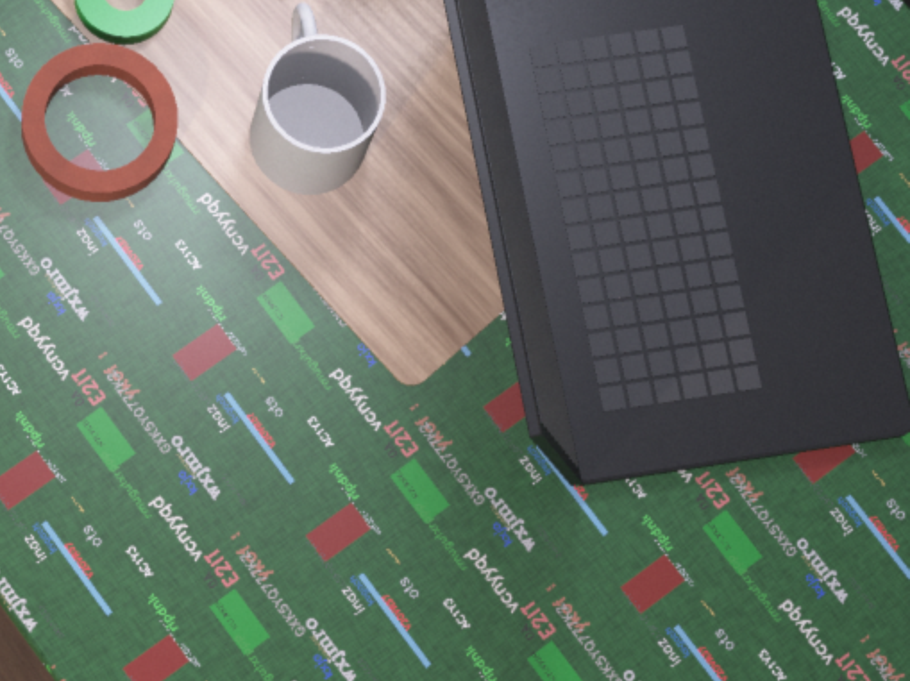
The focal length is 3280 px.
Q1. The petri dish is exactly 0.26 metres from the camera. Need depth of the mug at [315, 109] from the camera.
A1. It's 2.27 metres away.

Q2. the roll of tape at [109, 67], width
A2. That'd be about 0.11 metres.

